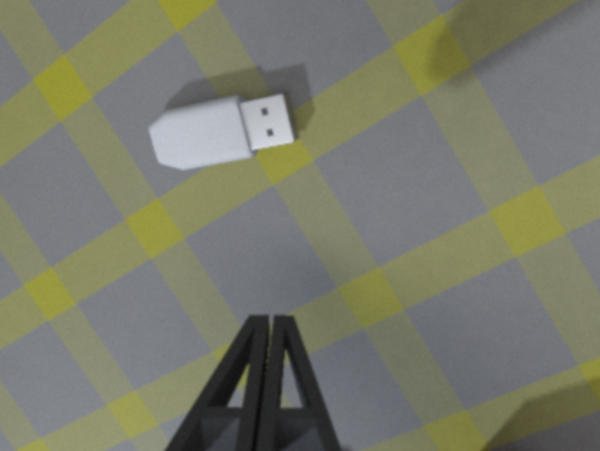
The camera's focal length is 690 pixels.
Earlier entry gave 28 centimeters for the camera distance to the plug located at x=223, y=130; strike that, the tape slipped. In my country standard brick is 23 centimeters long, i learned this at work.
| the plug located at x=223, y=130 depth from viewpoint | 17 centimeters. |
